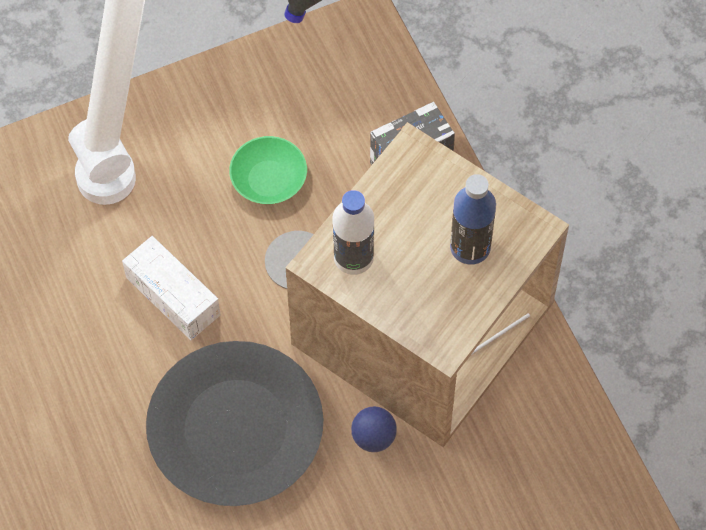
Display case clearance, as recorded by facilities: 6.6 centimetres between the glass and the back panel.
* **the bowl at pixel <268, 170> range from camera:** 315 centimetres
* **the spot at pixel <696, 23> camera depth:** 424 centimetres
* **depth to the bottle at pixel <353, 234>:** 268 centimetres
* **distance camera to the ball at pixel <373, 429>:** 289 centimetres
